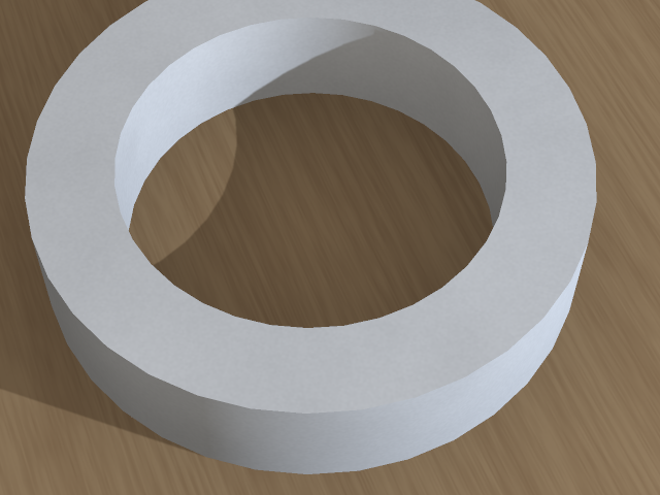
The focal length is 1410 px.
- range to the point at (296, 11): 29.6 centimeters
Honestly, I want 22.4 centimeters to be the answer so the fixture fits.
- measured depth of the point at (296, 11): 29.6 centimeters
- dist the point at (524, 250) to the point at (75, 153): 8.9 centimeters
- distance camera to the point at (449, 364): 24.8 centimeters
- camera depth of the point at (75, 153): 27.4 centimeters
